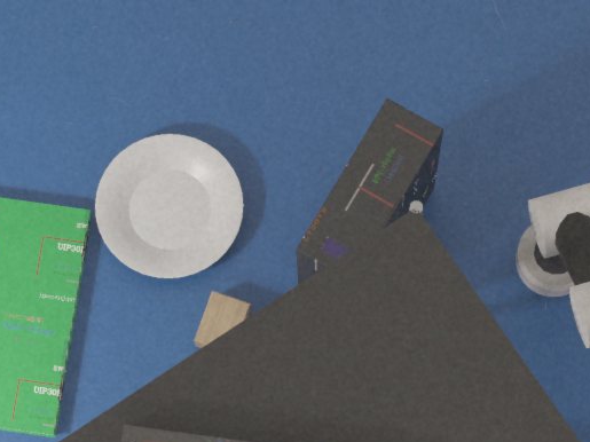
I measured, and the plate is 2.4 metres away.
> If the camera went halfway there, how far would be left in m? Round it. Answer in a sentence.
That would be 1.2 metres.
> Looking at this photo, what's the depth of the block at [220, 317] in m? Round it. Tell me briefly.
2.4 metres.
